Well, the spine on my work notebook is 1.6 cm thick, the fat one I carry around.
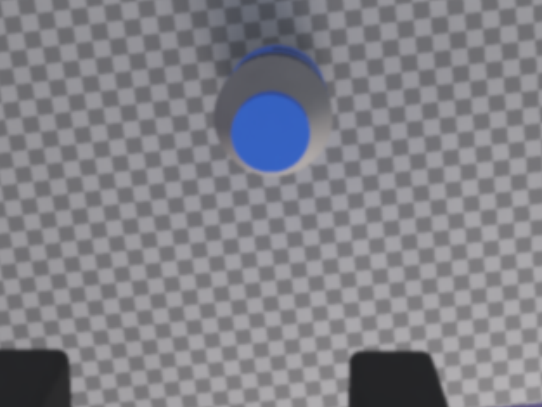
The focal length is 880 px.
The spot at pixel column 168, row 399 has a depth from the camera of 51.6 cm.
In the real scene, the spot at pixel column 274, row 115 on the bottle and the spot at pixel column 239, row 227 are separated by 16.5 cm, point to point.
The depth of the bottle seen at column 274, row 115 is 33.3 cm.
